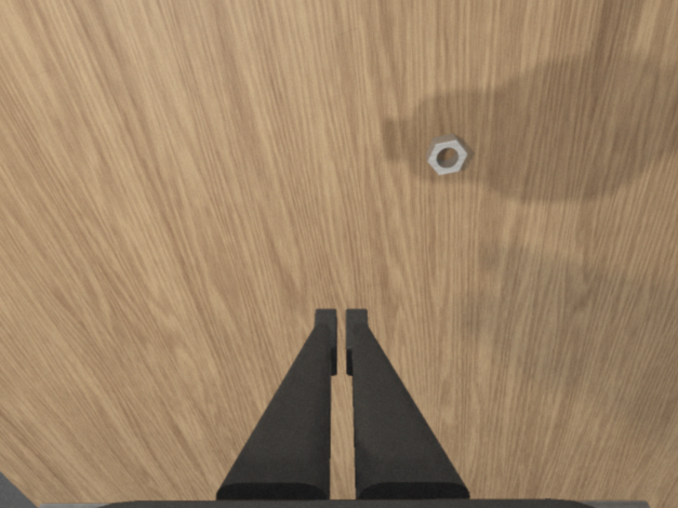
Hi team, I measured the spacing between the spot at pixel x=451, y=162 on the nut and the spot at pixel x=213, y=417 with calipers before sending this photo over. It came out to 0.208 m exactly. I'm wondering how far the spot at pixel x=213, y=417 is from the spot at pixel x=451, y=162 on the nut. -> Straight line: 0.208 m.
